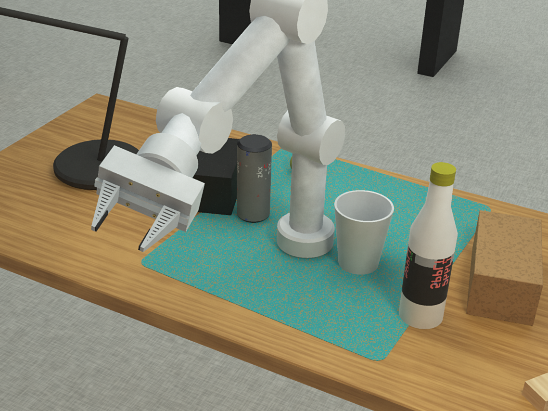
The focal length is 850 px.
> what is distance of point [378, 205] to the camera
Looks like 124.1 centimetres.
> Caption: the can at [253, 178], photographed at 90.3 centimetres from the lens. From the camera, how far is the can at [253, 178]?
90.3 centimetres from the camera.
